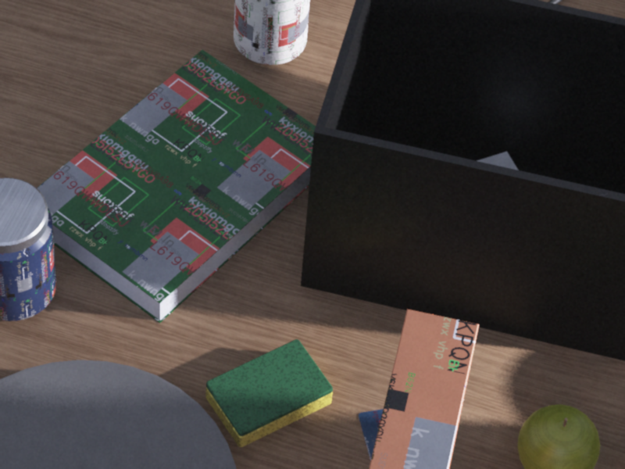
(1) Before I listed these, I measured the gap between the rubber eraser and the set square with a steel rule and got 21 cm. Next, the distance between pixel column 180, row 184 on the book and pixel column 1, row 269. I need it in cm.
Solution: 21
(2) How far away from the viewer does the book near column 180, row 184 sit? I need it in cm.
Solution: 200
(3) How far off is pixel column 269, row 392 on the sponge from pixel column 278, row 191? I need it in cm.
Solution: 21
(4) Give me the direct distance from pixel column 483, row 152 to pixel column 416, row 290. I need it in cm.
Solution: 20
